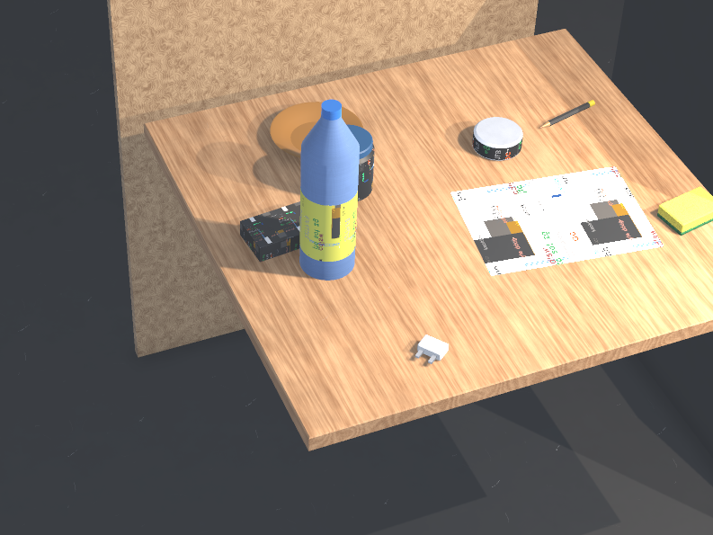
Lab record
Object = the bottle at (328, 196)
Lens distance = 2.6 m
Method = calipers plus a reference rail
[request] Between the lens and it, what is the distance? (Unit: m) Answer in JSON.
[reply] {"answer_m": 2.6}
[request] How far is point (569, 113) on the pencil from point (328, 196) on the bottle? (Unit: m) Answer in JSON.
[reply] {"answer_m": 0.65}
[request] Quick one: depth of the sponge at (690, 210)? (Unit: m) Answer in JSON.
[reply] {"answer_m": 2.84}
